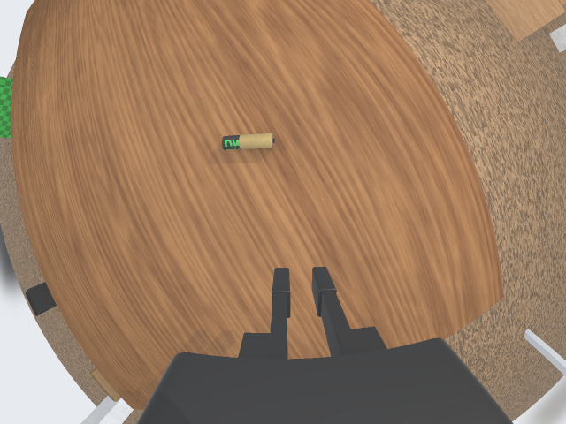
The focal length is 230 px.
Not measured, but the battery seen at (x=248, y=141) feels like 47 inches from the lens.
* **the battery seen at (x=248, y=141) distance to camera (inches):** 8
